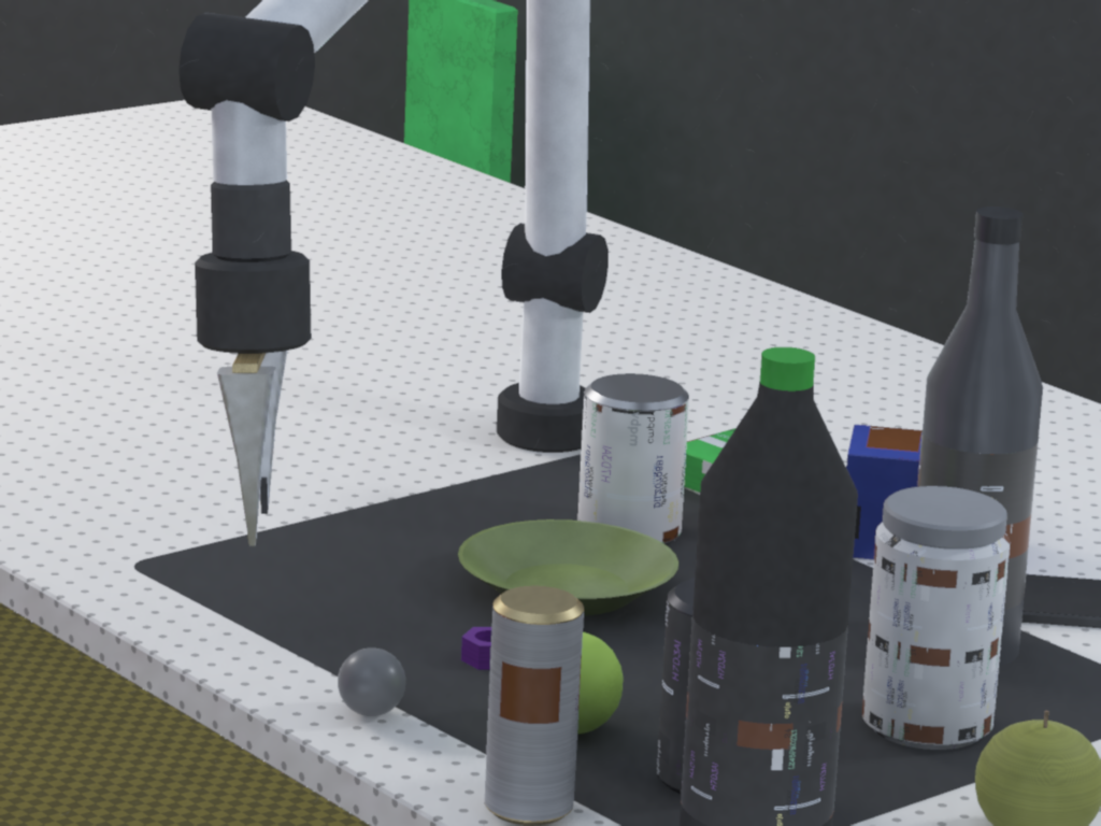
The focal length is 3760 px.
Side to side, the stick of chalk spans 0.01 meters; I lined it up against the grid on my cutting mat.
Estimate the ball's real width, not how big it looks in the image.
0.04 meters
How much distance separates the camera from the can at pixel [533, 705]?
2.19 meters
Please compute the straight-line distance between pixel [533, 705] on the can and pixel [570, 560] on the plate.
0.44 meters
